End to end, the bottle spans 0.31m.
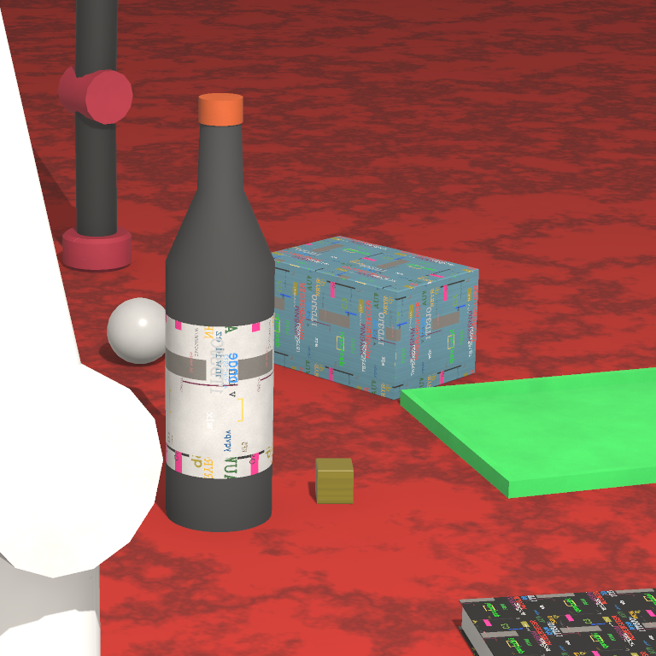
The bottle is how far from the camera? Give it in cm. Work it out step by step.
Real span = 31.0 cm (your figure)
Edge pixels: (219, 93), (219, 531)
Span in pixels = 531 - 93 = 438 px
Focal length: about 2080 px
Distance from the camera = focal length * real span / span in pixels = 2080 * 31.0 / 438 = 147.2 cm
